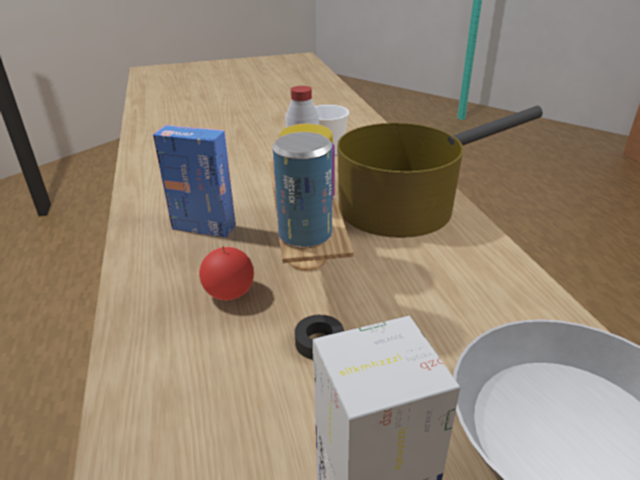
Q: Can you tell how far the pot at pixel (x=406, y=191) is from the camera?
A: 30.2 inches.
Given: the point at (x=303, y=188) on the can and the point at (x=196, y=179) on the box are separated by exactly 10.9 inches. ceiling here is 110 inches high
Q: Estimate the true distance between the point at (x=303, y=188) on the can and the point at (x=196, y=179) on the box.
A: 10.9 inches.
